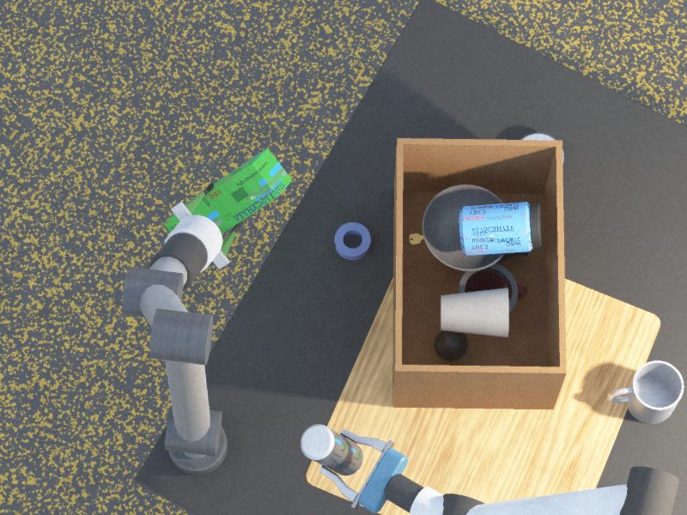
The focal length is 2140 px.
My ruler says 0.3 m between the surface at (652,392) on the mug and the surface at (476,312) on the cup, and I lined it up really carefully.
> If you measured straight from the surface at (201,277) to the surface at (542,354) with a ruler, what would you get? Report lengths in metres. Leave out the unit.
0.94
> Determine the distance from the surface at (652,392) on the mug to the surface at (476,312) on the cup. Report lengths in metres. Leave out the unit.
0.3
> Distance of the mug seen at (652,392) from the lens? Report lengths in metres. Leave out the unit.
2.89
